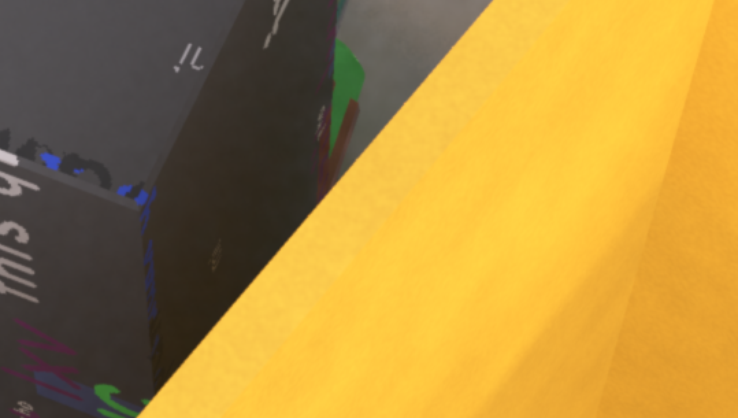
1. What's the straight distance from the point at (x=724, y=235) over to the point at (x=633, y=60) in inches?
2.6
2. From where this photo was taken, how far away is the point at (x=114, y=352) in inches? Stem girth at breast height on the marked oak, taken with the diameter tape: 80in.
14.2
